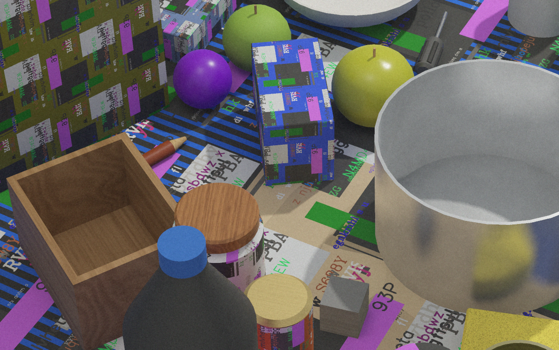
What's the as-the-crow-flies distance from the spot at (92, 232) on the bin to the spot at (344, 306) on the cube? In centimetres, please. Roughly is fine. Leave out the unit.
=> 25
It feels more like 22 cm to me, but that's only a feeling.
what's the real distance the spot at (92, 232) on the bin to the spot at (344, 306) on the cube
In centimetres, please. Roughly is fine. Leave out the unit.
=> 25
